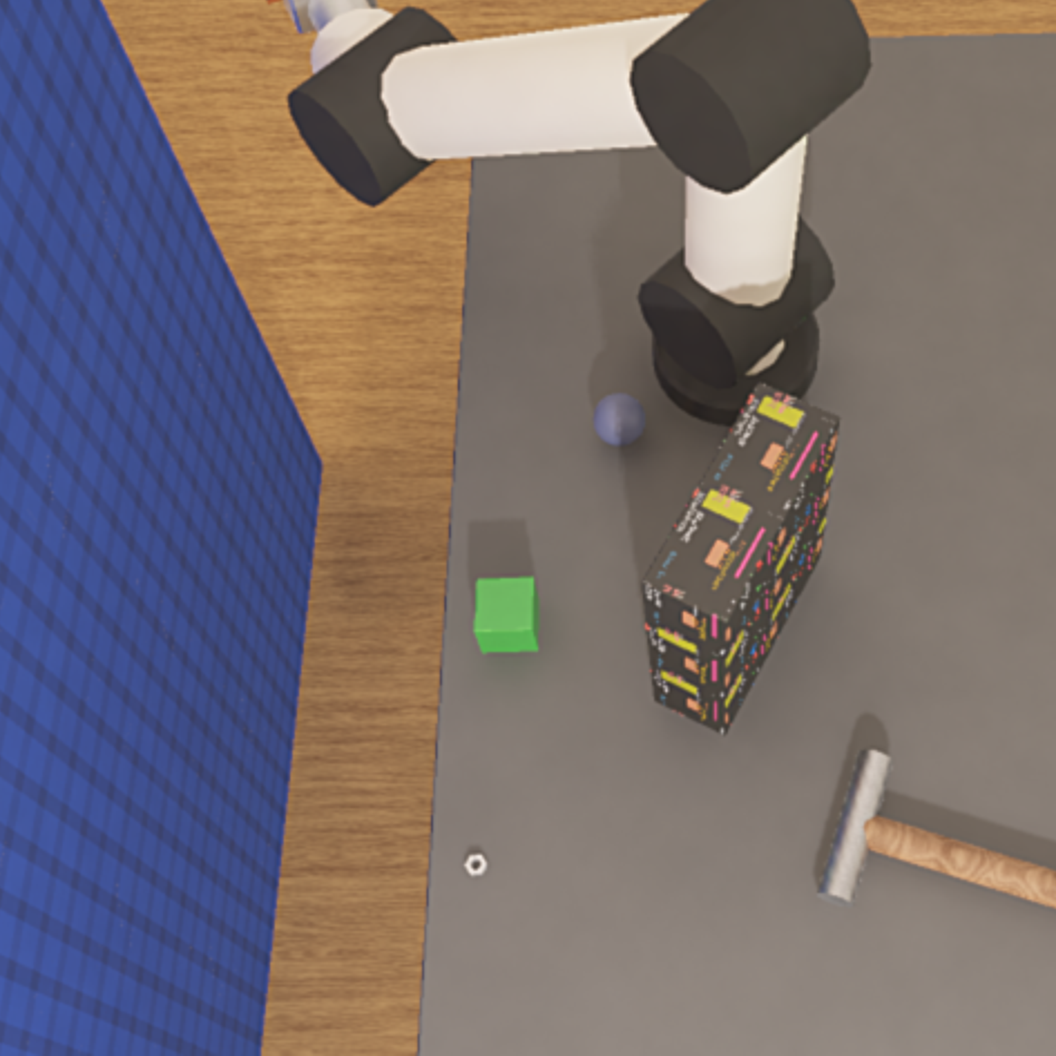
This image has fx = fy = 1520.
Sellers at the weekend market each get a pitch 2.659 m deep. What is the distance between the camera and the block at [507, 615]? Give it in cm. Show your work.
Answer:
True span: about 4.5 cm
Endpoints: (476, 615), (536, 615)
Span in pixels = 536 - 476 = 60 px
Distance = focal length * true span / span in pixels = 1520 * 4.5 / 60 = 114.0 cm
